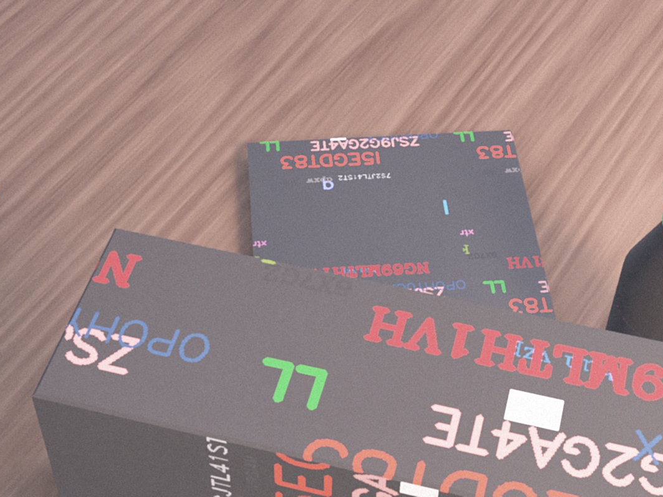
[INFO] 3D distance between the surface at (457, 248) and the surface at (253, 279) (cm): 37.2
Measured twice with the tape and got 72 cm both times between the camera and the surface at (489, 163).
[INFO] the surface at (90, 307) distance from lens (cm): 31.3
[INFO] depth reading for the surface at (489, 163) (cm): 72
